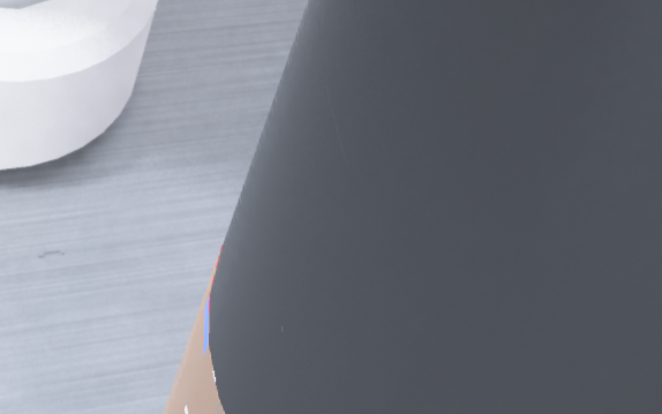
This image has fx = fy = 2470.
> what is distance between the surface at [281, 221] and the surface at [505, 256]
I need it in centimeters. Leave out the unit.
4
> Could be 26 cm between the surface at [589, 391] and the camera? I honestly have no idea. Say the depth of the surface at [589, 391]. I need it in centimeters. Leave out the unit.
24.2
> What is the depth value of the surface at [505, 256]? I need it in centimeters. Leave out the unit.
23.6
